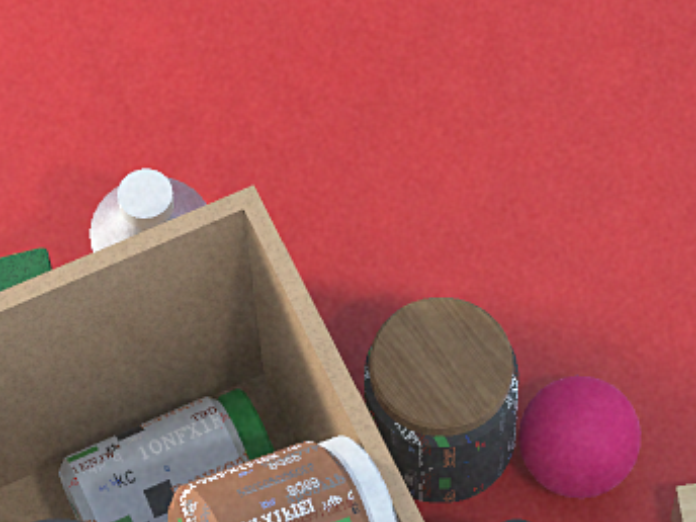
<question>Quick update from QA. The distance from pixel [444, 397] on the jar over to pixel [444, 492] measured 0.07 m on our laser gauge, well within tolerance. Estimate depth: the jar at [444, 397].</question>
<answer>1.39 m.</answer>
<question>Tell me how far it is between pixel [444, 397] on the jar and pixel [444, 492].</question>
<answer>0.07 m.</answer>
